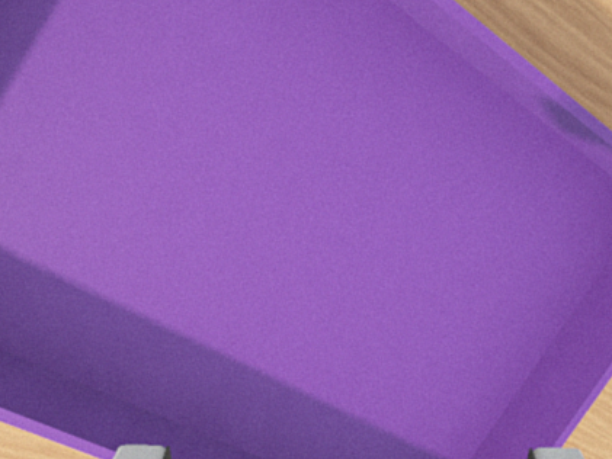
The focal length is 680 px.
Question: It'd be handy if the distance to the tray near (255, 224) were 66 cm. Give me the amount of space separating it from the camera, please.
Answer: 26.6 cm.

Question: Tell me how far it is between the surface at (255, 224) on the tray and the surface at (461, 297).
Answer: 9.8 cm.

